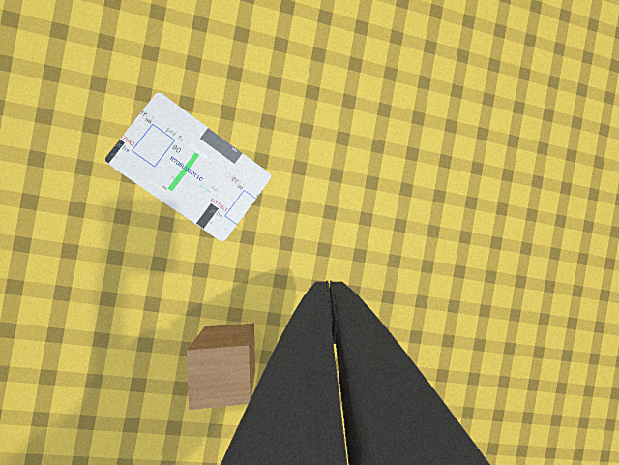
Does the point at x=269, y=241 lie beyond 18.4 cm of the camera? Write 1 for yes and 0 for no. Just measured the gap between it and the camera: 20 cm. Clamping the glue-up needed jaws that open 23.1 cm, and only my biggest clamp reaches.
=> 1
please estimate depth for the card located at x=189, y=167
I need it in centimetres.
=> 19 cm
